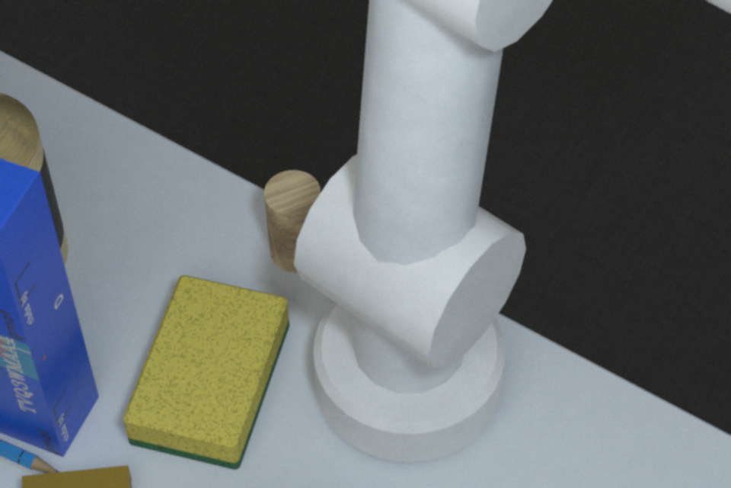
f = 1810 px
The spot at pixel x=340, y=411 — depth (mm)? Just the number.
854
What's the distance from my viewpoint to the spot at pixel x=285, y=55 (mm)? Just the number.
2060
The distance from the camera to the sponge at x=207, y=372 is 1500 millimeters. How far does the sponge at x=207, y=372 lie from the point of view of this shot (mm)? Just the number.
1500
